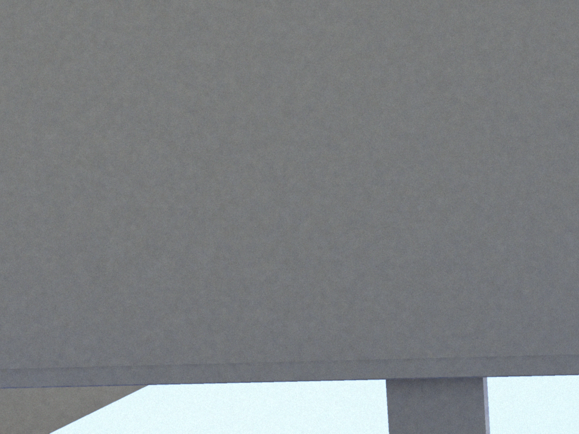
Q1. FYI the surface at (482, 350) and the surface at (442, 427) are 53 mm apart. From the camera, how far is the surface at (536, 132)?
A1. 908 mm

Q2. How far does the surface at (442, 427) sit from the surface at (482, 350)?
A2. 53 mm

